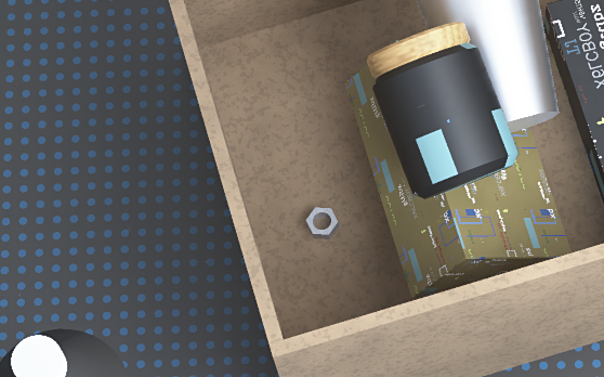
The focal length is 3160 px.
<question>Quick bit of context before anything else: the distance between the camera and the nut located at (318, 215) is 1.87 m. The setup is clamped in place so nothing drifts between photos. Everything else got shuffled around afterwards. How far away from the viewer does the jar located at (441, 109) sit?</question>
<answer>1.72 m</answer>
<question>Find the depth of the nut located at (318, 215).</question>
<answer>1.87 m</answer>
